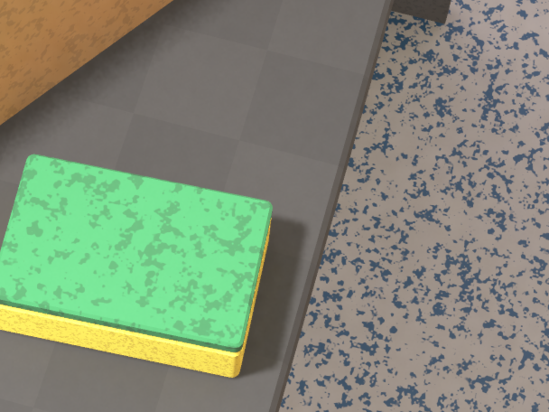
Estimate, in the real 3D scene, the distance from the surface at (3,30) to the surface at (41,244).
2.9 inches.

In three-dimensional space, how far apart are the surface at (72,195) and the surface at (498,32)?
46.6 inches.

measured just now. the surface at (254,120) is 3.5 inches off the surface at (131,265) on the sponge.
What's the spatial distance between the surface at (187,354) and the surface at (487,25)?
47.3 inches.

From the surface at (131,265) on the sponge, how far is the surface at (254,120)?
3.5 inches.

